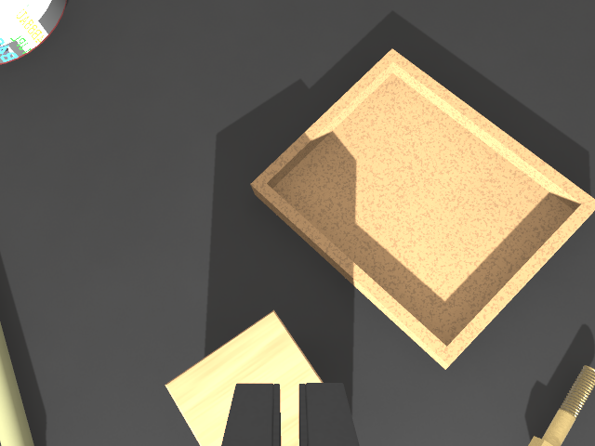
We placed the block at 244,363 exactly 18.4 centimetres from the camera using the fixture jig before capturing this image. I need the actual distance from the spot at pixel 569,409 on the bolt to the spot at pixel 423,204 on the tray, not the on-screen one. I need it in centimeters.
Straight line: 7.6cm.
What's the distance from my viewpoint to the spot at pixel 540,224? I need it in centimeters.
22.8cm.
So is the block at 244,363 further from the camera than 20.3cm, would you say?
no
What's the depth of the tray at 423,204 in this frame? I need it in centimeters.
The depth is 23.4cm.
